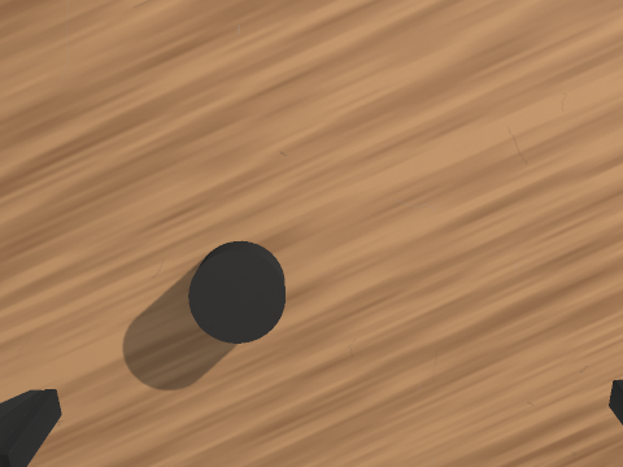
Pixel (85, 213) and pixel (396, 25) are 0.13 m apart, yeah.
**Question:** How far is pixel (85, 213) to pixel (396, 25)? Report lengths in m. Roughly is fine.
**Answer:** 0.13 m

